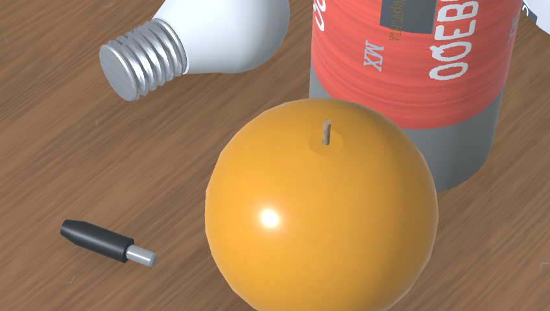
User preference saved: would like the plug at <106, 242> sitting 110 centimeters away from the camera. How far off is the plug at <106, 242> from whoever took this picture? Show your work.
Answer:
Actual size ≈ 3.9 cm
Edges: (61, 226), (155, 261)
Apparent size = √((155 - 61)² + (261 - 226)²) = 100 px
Focal length ≈ 1390 px
Depth = focal length × actual size / apparent size = 1390 × 3.9 / 100 = 54.2 cm
